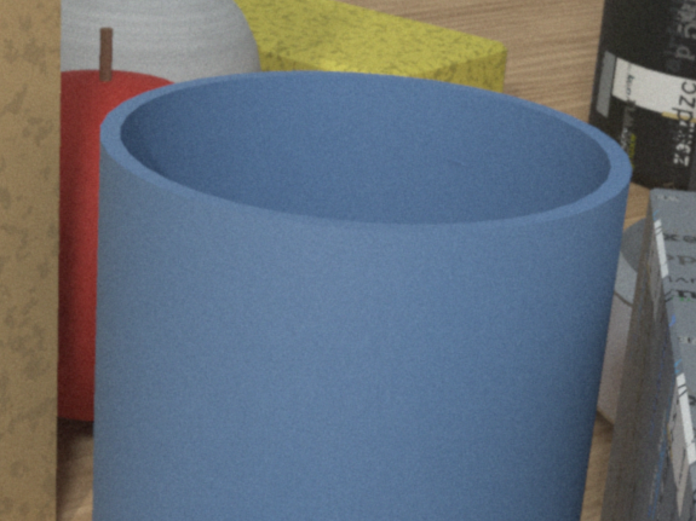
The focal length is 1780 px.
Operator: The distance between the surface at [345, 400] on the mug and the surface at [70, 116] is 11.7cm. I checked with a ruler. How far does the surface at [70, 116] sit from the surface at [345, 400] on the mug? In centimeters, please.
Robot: 11.7cm
